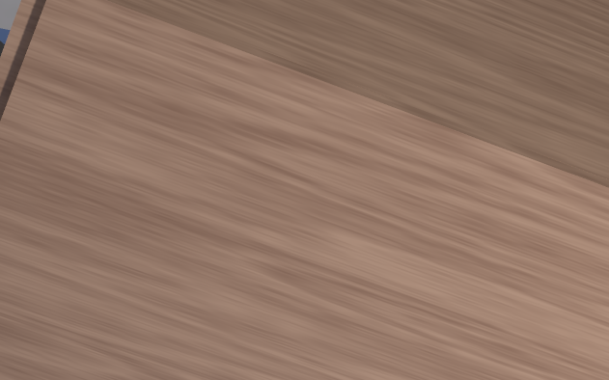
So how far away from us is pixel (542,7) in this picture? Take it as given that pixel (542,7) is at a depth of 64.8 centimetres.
64.8 centimetres.
